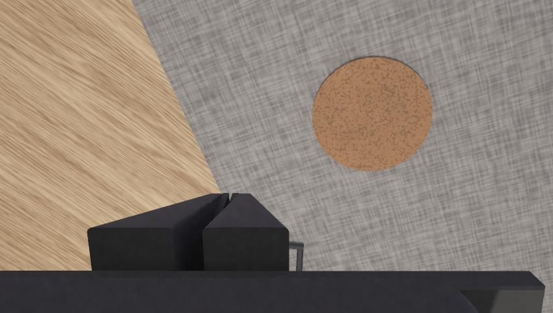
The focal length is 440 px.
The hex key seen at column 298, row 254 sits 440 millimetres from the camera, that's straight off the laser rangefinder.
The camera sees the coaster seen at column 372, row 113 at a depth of 380 millimetres.
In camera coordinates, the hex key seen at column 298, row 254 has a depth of 440 millimetres.
